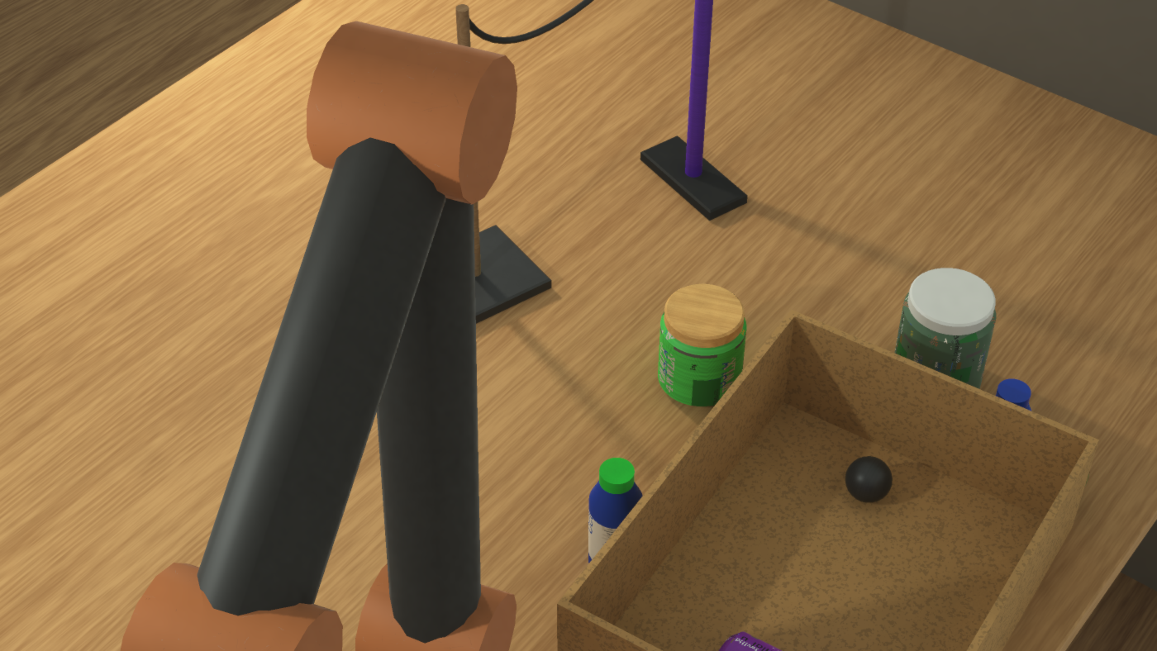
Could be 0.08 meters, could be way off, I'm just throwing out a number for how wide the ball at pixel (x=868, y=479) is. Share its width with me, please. ~0.04 meters.
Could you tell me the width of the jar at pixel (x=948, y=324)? ~0.09 meters.
